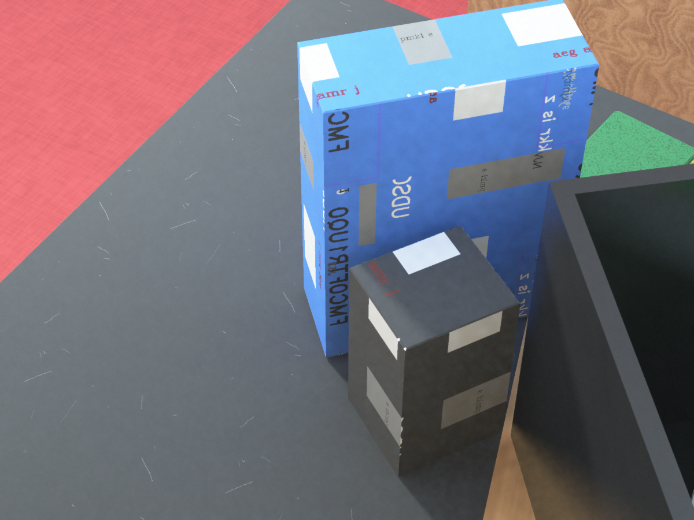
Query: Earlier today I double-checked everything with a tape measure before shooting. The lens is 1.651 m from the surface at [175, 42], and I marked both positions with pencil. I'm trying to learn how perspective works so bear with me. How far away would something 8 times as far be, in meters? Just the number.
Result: 13.208
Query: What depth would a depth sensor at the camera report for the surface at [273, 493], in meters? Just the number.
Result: 0.691
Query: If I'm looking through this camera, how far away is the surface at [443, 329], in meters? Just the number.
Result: 0.631
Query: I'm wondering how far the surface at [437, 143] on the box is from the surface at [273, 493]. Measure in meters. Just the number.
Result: 0.18
